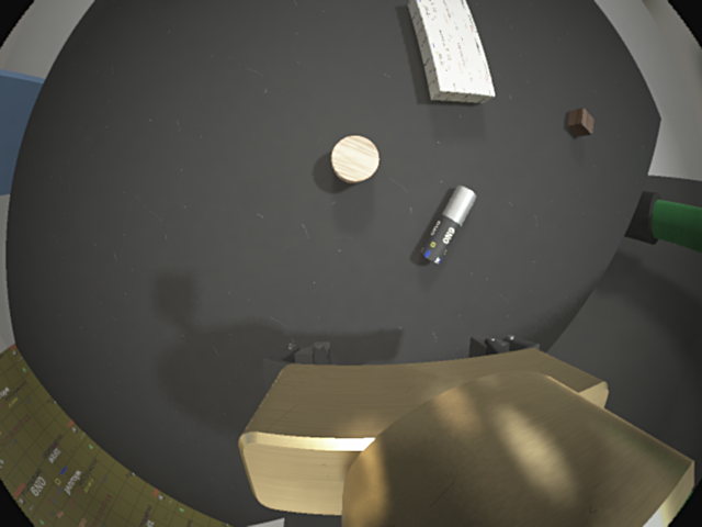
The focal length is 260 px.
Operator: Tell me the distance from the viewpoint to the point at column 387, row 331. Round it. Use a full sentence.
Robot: The camera sees the point at column 387, row 331 at a depth of 0.23 metres.
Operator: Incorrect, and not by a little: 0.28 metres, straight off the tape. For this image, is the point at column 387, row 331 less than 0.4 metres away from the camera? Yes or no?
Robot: yes
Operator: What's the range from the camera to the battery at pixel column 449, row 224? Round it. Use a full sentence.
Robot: The battery at pixel column 449, row 224 sits 0.23 metres from the camera.
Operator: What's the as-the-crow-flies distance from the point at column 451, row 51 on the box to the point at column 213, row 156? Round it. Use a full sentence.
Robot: The segment joining the point at column 451, row 51 on the box and the point at column 213, row 156 has a length of 0.26 metres.
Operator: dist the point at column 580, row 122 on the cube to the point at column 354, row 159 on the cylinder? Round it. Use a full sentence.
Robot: As the crow flies, the point at column 580, row 122 on the cube to the point at column 354, row 159 on the cylinder is 0.31 metres.
